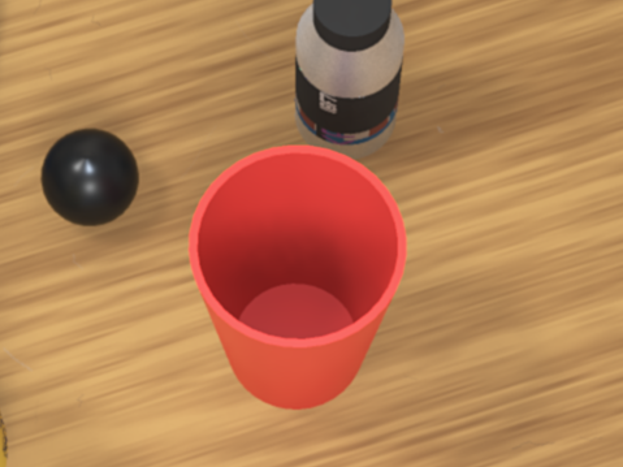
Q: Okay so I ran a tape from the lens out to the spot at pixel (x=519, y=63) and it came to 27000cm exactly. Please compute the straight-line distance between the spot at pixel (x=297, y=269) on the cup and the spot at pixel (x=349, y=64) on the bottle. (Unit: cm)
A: 9cm
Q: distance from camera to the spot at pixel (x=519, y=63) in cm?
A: That 27000cm doesn't fit this picture. I'd estimate 103cm.
